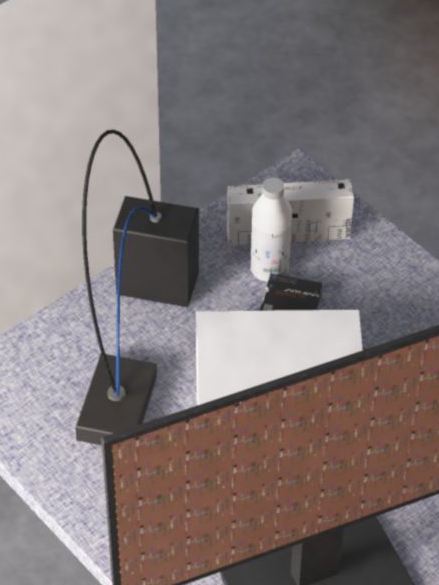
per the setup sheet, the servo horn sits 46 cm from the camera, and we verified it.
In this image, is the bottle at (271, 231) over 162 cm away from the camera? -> Yes
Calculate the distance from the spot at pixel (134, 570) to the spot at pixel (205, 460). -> About 19 cm
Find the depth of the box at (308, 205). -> About 261 cm
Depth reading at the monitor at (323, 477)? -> About 208 cm
